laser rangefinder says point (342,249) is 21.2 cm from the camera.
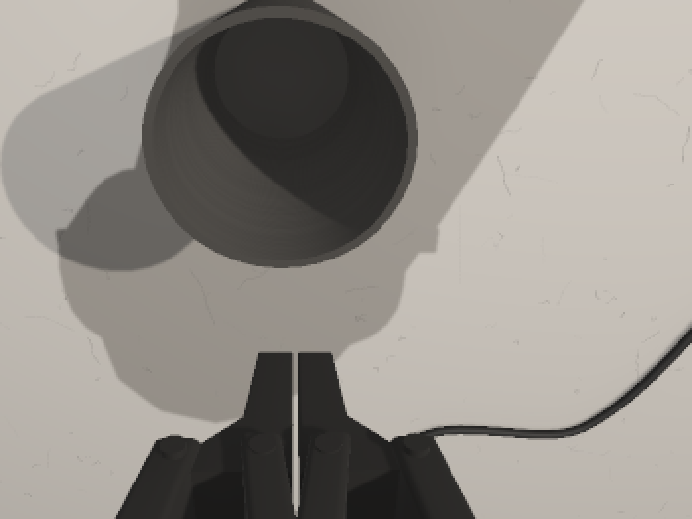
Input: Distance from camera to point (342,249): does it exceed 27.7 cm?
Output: No
